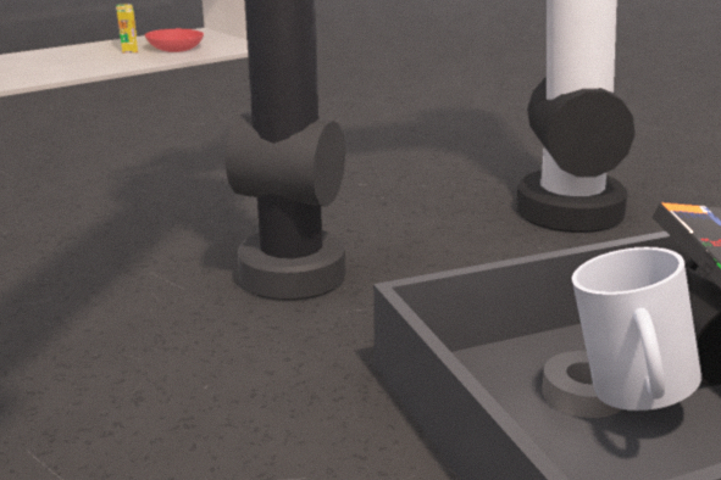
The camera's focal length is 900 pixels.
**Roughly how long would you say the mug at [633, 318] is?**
11.9 cm

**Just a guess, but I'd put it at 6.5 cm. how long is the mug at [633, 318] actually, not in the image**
11.9 cm

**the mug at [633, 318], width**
7.5 cm

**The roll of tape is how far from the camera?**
67.5 cm

